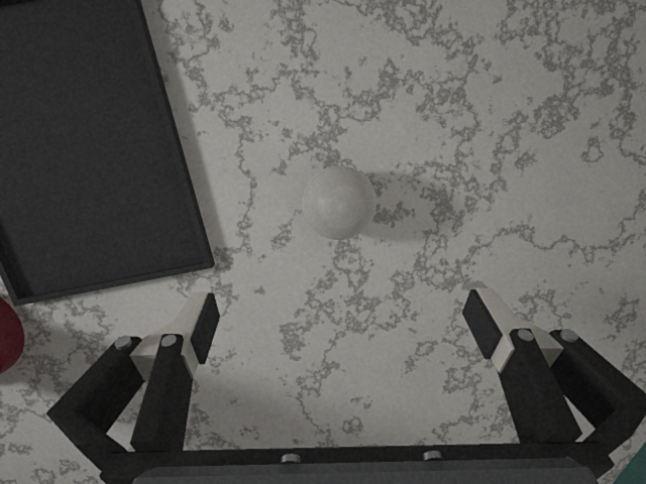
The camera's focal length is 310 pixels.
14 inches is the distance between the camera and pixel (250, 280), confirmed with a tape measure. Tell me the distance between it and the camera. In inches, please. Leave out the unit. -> 14
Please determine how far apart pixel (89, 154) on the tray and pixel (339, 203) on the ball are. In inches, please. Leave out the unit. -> 10
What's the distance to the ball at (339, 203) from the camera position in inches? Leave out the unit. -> 11
